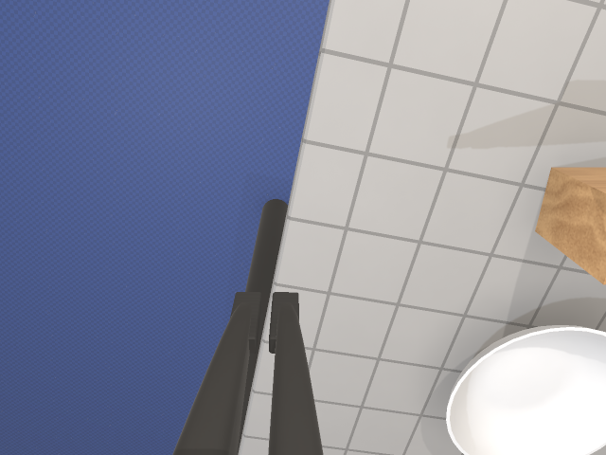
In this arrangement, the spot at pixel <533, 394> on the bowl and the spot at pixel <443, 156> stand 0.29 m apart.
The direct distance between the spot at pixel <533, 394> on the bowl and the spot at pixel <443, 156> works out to 0.29 m.
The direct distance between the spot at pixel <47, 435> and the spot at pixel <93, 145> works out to 1.517 m.
